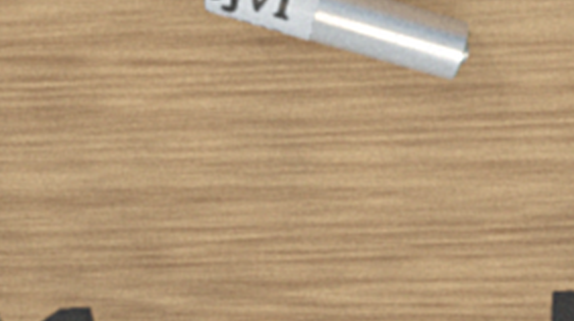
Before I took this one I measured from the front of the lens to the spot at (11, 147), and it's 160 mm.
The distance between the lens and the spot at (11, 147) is 160 mm.
